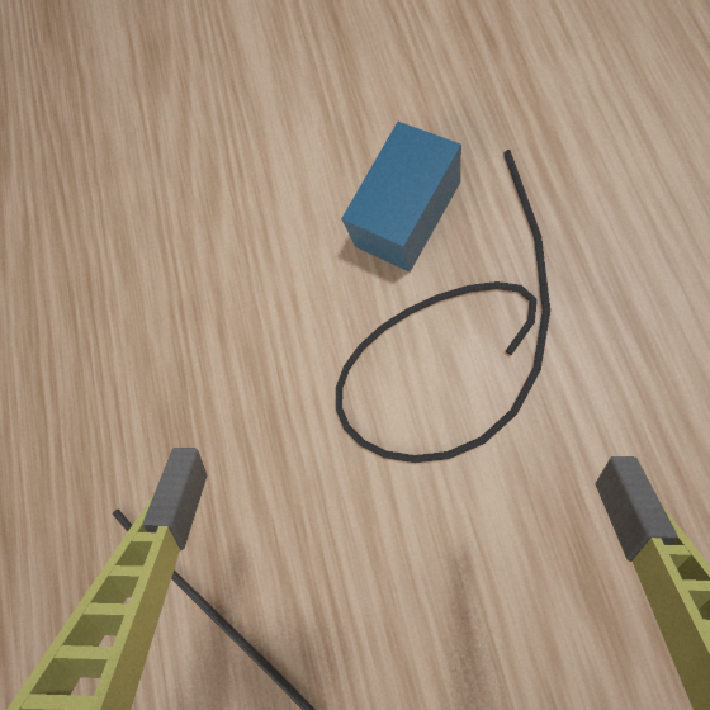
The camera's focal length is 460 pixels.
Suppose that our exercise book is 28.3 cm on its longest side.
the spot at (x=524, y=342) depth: 28.8 cm.
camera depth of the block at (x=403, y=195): 27.8 cm.
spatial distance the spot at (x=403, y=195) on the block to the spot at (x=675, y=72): 20 cm.
